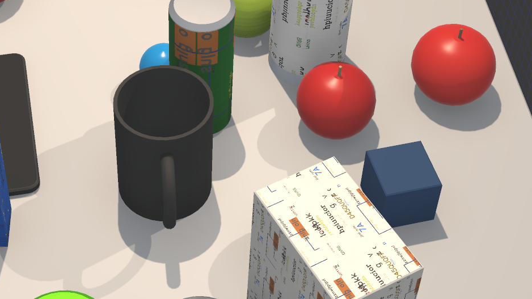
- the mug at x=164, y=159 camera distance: 0.887 m
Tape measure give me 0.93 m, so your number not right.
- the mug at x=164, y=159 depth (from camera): 0.93 m
